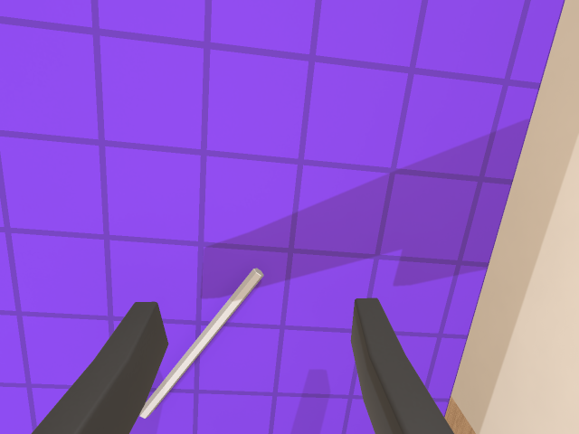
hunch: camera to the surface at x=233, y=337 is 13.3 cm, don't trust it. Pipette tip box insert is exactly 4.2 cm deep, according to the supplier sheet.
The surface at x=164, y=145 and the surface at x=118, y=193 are 2.2 cm apart.
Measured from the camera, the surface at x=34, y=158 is 10.4 cm away.
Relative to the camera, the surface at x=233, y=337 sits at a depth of 12.6 cm.
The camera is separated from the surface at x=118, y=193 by 10.8 cm.
